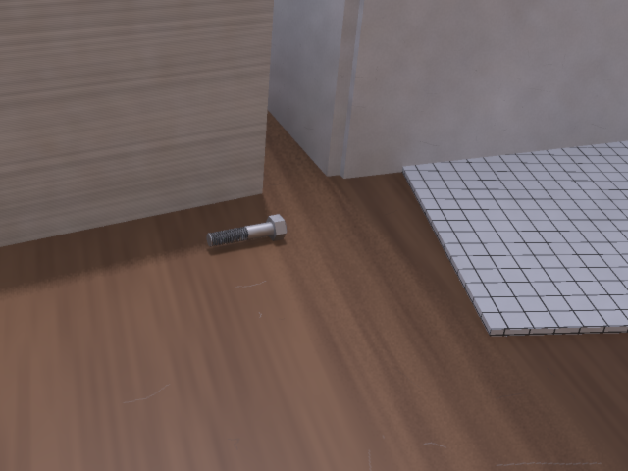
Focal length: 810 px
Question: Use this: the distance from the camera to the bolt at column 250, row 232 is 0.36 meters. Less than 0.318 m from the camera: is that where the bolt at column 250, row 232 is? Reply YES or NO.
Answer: NO

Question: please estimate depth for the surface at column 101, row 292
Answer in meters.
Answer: 0.323 m

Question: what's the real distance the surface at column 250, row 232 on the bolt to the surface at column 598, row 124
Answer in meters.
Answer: 0.238 m

